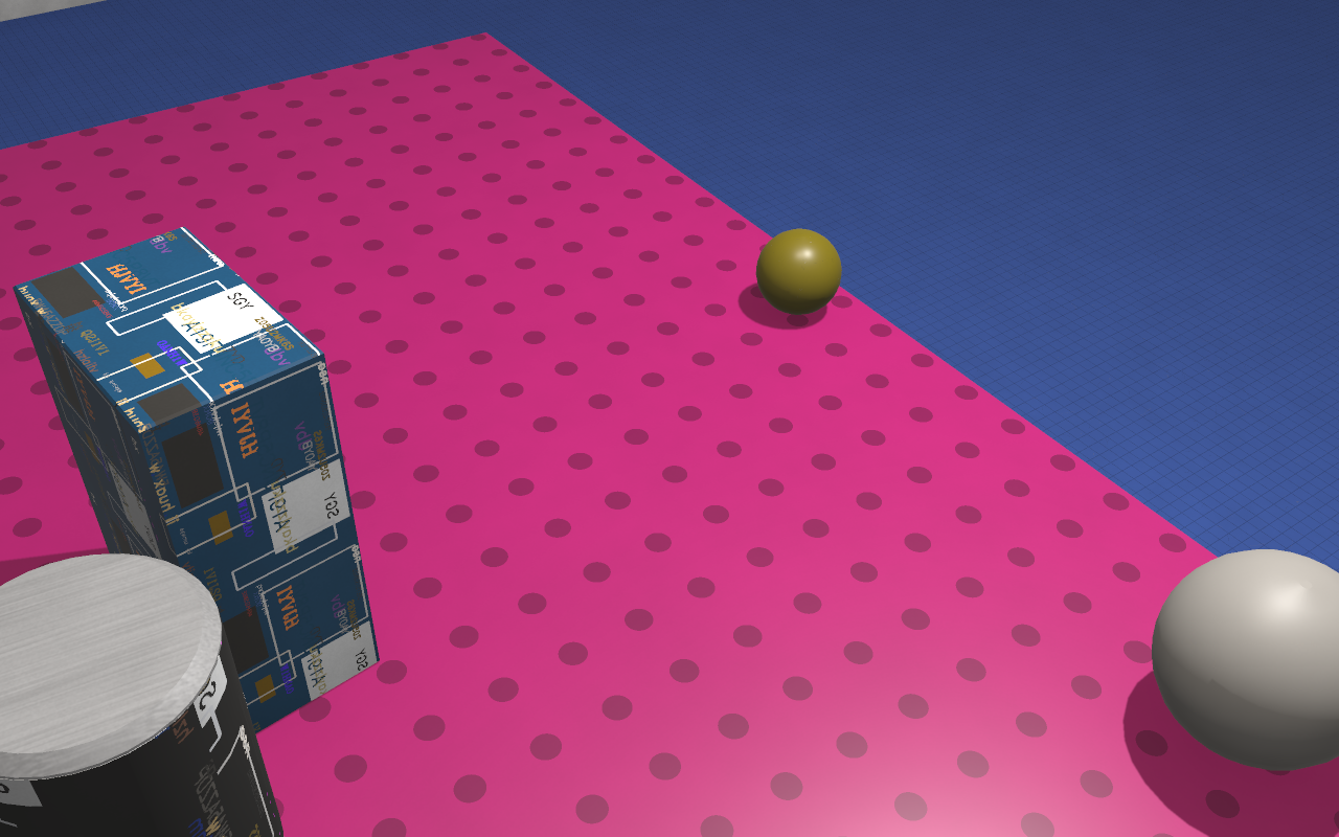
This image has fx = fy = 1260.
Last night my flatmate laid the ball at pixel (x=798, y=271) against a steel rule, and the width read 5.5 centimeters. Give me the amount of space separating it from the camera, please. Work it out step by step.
Real size ≈ 5.5 cm (from the question)
Opposite edges: (756, 272), (841, 272)
Size in pixels = 841 − 756 = 85 px
Distance = focal length × real size / size in pixels = 1260 × 5.5 / 85 = 81.5 cm
